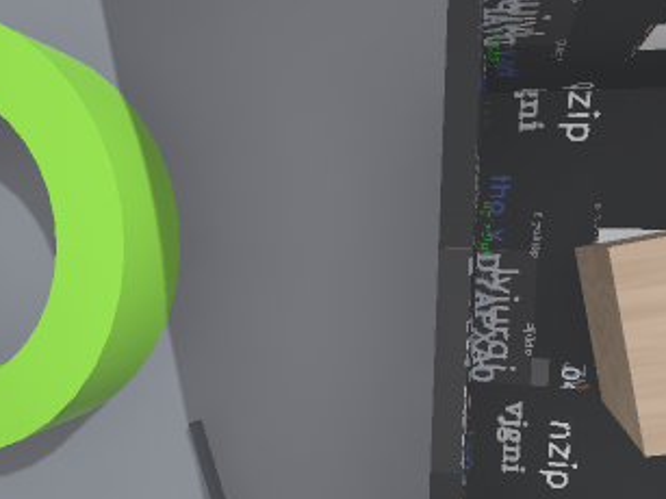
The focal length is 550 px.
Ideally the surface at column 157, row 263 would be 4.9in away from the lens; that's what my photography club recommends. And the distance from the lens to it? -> 5.7in, roughly.
